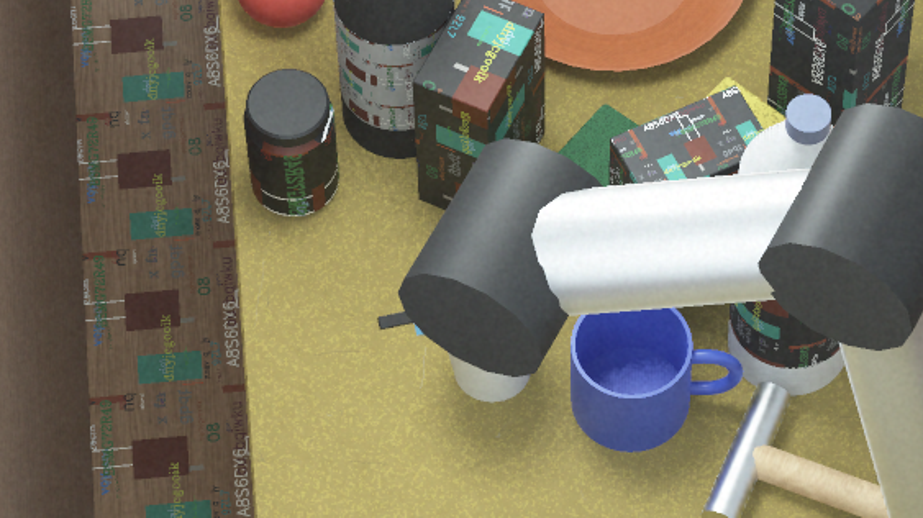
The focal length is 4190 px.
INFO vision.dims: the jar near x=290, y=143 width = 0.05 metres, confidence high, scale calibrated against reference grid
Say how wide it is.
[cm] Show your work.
Actual span ≈ 5.0 cm, as given
There's nothing to calculate: the width is 5.0 cm.
